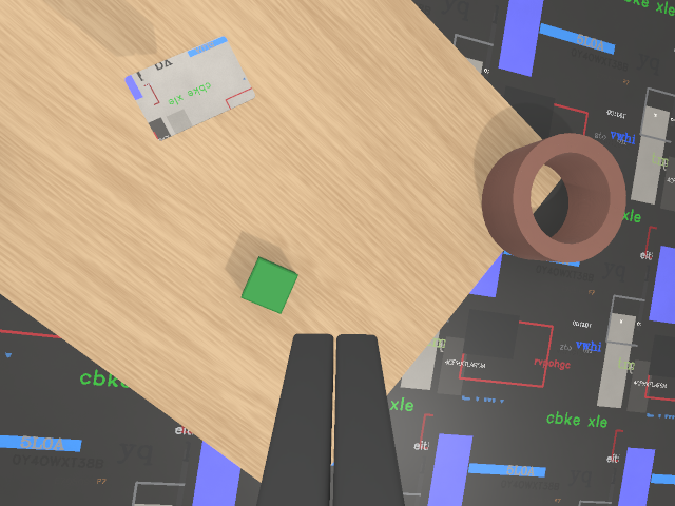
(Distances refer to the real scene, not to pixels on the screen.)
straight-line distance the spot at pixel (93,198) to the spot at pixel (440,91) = 0.303 m
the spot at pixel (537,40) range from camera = 0.387 m
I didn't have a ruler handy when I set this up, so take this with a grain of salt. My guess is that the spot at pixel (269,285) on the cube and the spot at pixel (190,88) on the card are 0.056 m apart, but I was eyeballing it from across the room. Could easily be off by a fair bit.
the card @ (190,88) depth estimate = 0.329 m
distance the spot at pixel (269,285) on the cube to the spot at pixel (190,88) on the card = 0.17 m
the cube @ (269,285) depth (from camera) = 0.315 m
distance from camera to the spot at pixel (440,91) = 0.37 m
